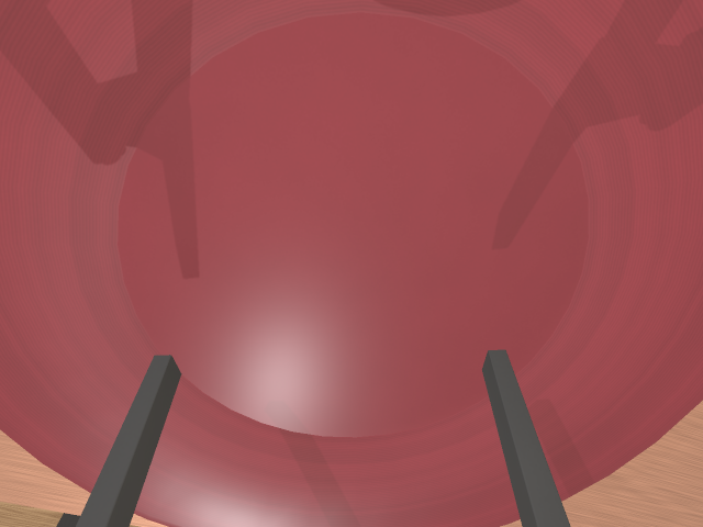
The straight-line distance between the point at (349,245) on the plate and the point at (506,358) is 6 centimeters.
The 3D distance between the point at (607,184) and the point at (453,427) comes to 11 centimeters.
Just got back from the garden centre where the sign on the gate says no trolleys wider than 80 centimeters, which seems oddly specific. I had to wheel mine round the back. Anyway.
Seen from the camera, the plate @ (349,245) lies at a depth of 14 centimeters.
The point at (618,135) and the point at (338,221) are 8 centimeters apart.
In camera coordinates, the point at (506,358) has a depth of 12 centimeters.
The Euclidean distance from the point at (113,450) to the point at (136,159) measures 8 centimeters.
